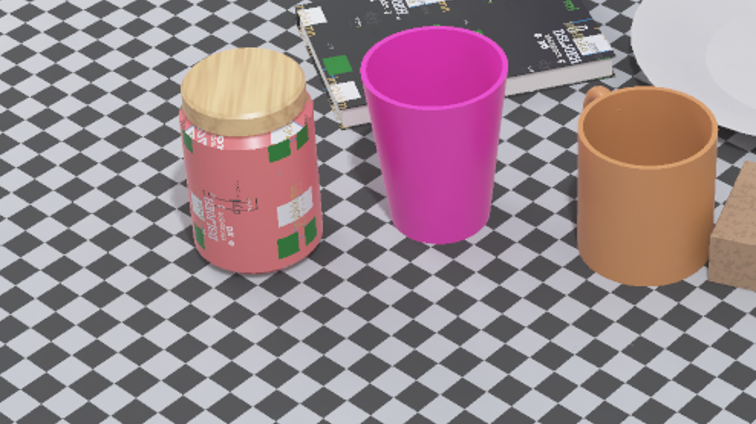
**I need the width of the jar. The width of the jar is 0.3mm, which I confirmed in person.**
That 0.3mm doesn't fit this picture. I'd estimate 70mm.

